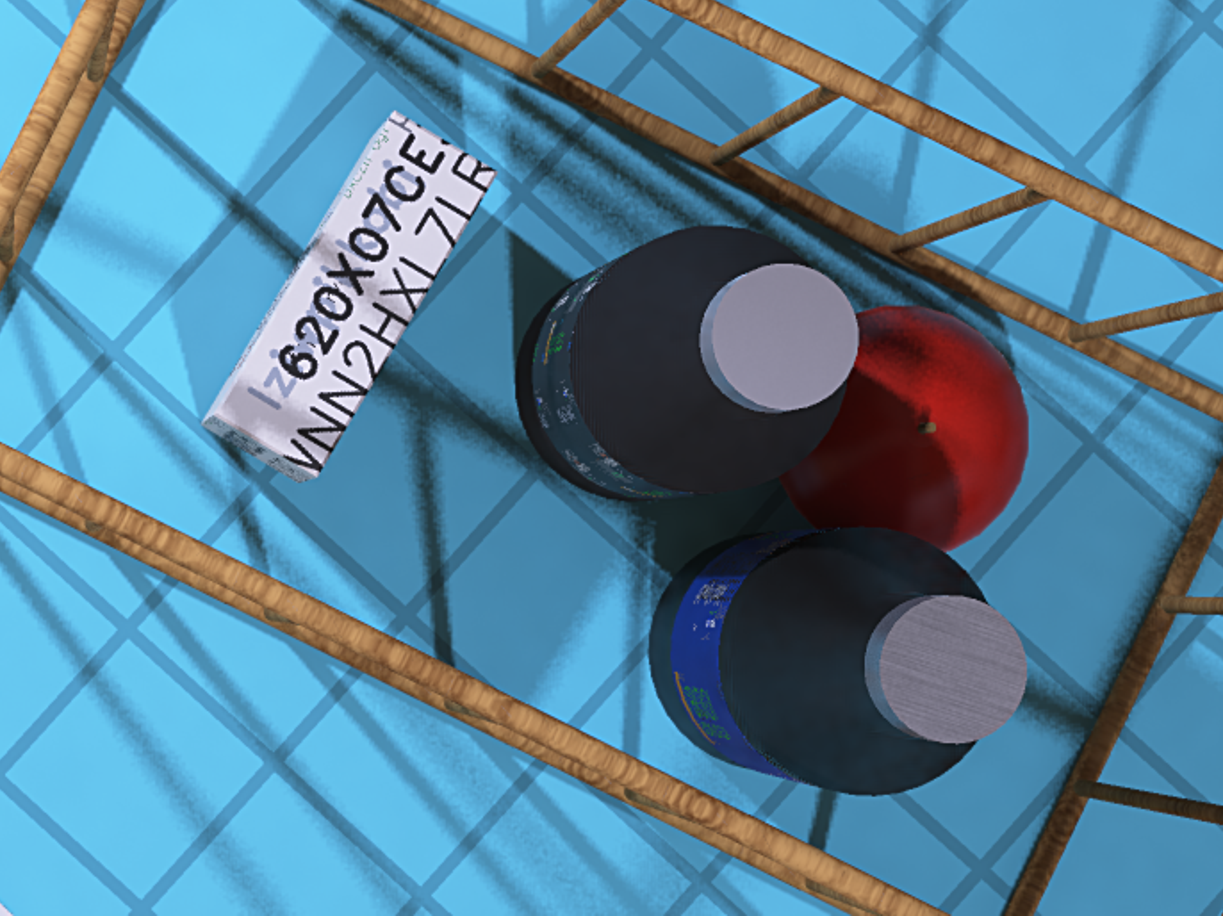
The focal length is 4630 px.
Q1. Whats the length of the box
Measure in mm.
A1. 89

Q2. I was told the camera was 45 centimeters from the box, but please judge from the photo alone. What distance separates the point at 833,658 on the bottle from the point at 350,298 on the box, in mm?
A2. 168

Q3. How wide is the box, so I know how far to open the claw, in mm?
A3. 30

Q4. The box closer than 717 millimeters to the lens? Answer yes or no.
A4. no

